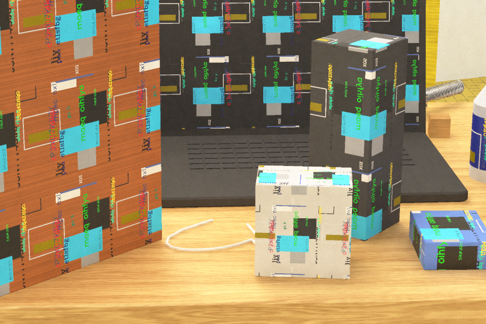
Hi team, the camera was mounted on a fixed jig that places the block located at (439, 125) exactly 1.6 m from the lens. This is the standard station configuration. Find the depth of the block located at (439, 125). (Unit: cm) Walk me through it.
Distance = 160.0 cm (your figure)
So the depth is 160.0 cm.
